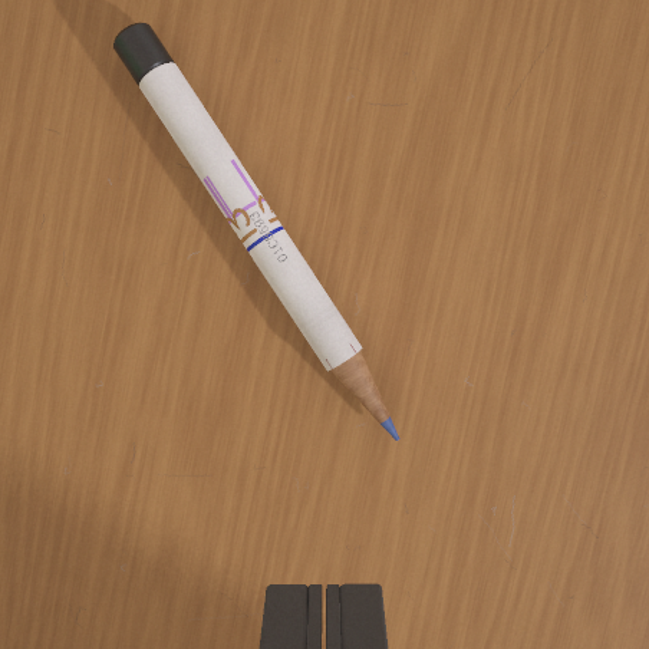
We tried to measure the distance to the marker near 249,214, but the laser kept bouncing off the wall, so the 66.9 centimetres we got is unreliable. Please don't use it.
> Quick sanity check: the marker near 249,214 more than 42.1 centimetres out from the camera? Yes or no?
no
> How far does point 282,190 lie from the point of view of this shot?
21 centimetres
